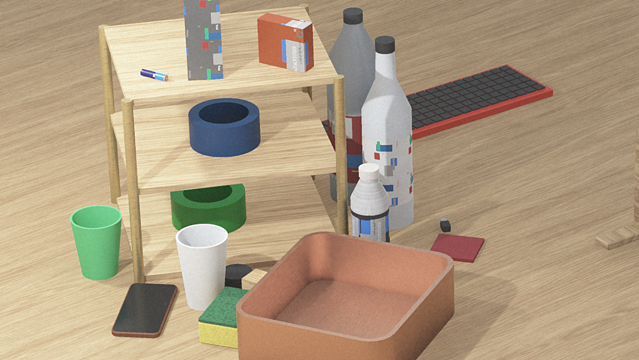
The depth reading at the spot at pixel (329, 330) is 13 feet.
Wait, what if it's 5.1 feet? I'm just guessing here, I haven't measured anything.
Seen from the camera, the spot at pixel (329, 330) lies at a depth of 13 feet.
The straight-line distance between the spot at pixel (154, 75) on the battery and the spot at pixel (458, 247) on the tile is 1.8 feet.
